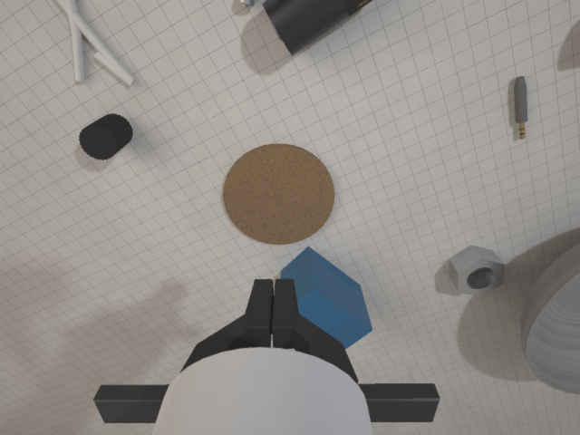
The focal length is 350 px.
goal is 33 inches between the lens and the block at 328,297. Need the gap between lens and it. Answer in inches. 10.7 inches.
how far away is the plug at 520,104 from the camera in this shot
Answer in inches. 9.6 inches.
